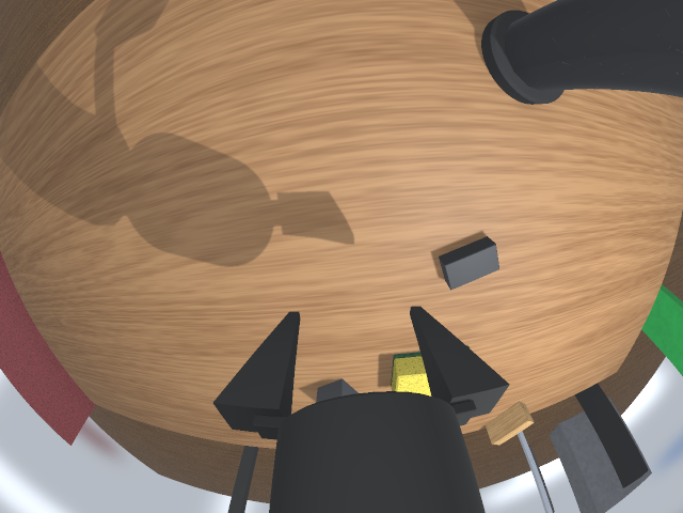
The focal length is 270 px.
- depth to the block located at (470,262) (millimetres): 221
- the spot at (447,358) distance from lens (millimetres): 123
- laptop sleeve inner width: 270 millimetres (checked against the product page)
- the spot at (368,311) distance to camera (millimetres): 269
